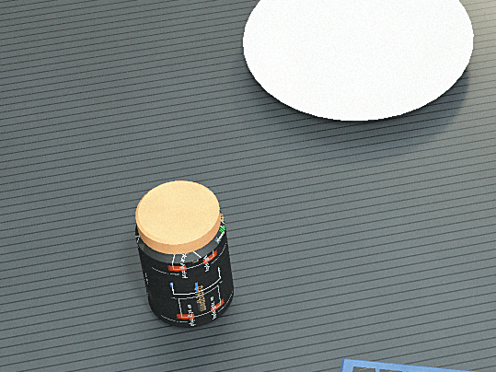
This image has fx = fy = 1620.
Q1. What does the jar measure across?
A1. 63 mm

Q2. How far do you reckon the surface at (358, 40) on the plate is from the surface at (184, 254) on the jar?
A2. 333 mm

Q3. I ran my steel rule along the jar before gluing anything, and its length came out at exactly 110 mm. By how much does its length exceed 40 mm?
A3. 70 mm

